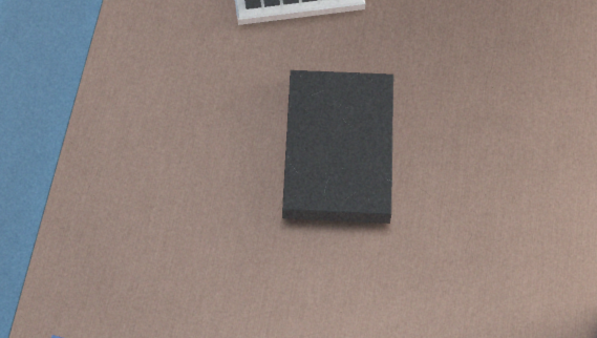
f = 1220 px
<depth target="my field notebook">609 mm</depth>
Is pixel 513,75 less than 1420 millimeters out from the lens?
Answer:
yes
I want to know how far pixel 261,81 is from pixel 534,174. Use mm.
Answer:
280
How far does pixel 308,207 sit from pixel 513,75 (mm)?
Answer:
255
